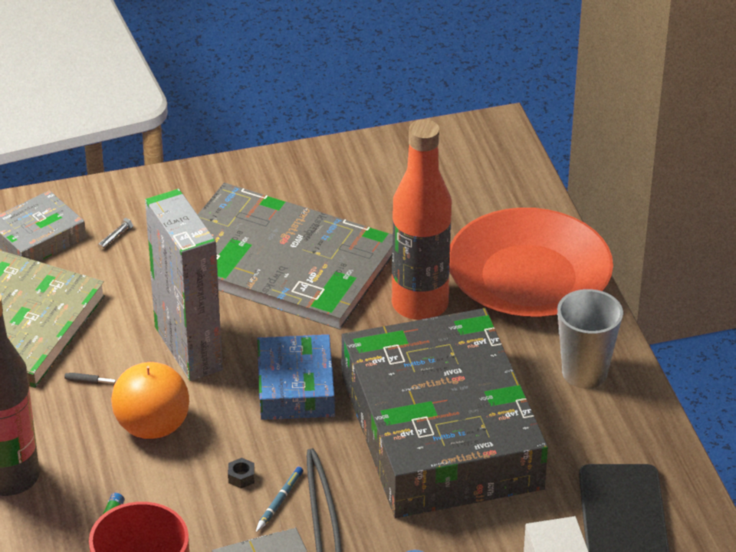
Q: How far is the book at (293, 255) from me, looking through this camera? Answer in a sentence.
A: The book at (293, 255) is at a depth of 8.4 ft.
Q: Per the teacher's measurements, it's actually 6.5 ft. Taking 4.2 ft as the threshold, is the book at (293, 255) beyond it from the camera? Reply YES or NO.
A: YES.
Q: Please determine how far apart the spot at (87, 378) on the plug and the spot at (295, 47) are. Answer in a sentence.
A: The Euclidean distance from the spot at (87, 378) on the plug to the spot at (295, 47) measures 5.1 ft.
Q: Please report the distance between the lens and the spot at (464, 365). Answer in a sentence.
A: The z-distance from the camera to the spot at (464, 365) is 6 ft.
